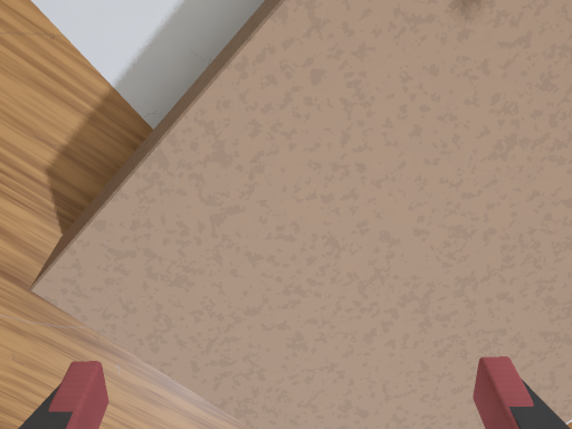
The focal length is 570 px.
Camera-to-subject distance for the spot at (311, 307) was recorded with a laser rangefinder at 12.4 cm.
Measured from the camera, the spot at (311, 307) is 12.4 cm away.
